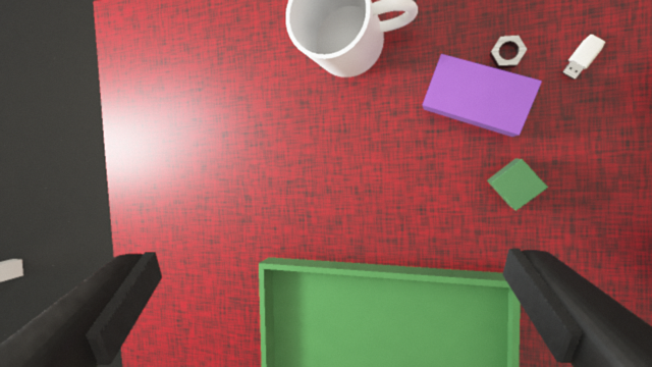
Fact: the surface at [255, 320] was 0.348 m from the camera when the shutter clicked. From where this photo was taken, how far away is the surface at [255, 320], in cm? 34.8 cm
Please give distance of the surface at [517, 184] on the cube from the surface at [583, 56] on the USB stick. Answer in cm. 9.6 cm
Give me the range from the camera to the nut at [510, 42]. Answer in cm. 26.5 cm
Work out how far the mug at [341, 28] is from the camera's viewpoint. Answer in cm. 30.3 cm
